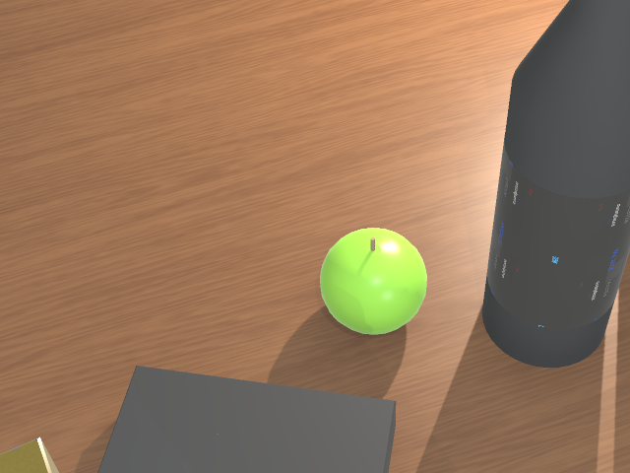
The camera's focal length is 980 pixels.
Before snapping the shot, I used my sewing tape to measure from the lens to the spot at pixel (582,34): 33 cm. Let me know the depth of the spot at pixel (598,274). roughly 40.2 cm
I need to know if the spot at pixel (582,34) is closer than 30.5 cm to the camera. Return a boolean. false
